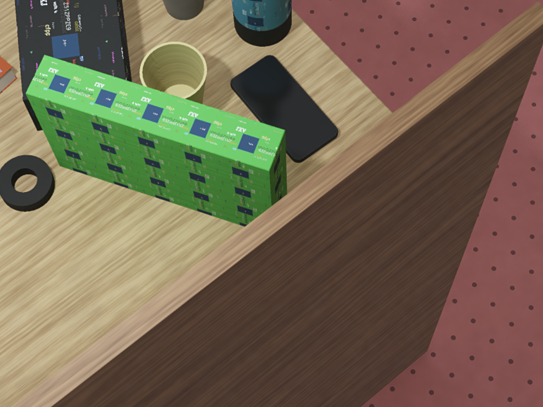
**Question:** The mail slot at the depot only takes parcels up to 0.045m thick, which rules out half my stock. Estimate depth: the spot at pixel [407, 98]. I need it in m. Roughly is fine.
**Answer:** 2.3

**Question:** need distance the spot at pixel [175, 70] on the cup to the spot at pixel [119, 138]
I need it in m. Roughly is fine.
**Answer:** 0.2

